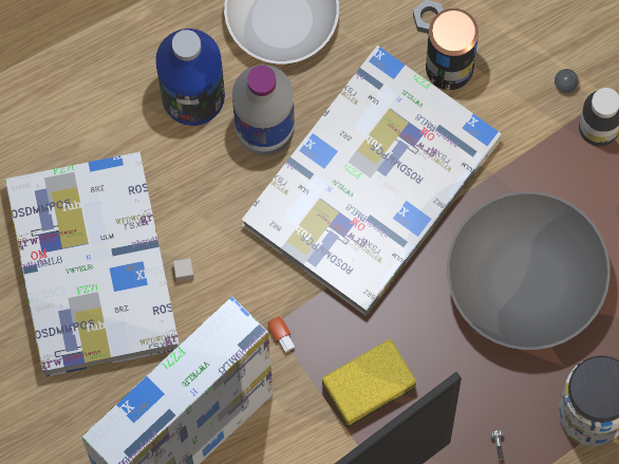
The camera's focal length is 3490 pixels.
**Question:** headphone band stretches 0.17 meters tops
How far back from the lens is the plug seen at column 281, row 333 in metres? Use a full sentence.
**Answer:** Relative to the camera, the plug seen at column 281, row 333 sits at a depth of 3.75 meters.

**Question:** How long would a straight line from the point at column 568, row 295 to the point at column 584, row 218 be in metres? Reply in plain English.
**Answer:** Straight-line distance, the point at column 568, row 295 to the point at column 584, row 218: 0.09 meters.

